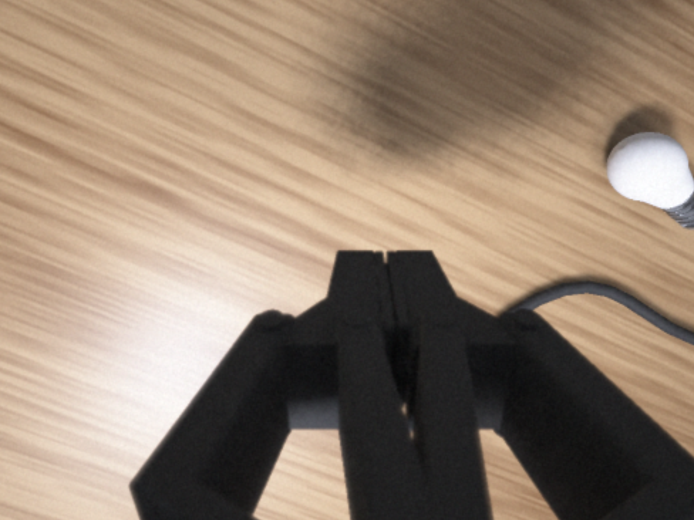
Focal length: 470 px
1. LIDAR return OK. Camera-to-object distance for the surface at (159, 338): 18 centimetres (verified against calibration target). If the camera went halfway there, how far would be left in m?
0.09 meters
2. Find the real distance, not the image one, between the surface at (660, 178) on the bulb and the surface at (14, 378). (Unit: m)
0.242 meters
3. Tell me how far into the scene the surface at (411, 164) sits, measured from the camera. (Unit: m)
0.173 meters
